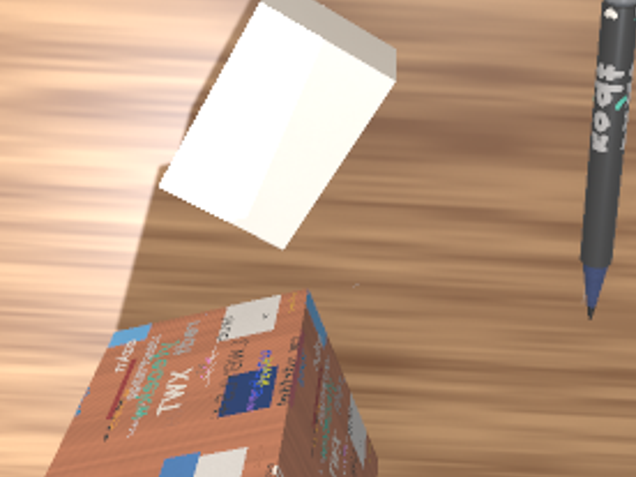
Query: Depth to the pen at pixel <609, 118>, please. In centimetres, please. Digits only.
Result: 17.3
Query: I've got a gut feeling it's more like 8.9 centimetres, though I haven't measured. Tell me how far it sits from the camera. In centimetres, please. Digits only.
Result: 17.3
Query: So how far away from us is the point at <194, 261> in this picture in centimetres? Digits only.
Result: 21.3
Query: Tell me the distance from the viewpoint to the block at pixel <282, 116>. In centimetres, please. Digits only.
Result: 16.8
